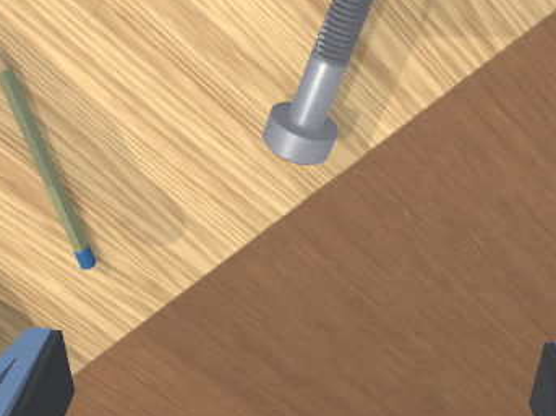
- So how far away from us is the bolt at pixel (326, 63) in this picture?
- Around 242 millimetres
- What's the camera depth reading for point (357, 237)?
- Around 1310 millimetres
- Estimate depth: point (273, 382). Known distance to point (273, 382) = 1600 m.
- 1600 m can't be right. It looks like about 1585 millimetres.
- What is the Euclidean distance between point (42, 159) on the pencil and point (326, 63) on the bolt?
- Around 143 millimetres
